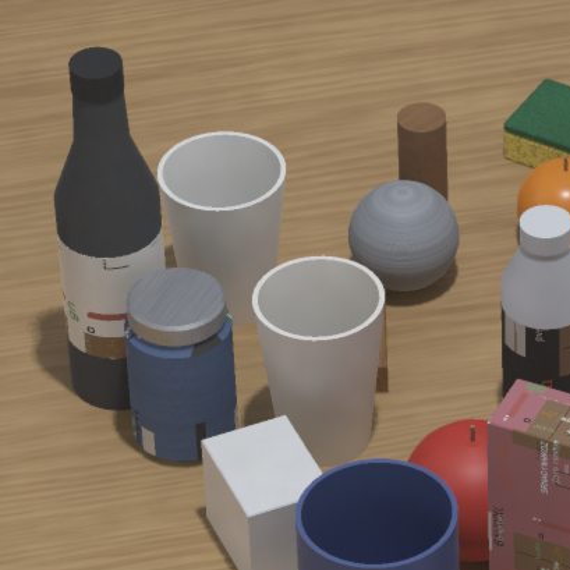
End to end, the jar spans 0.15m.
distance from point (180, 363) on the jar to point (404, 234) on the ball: 0.26m.
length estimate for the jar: 0.15m.
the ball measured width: 0.09m.
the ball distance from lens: 3.6m.
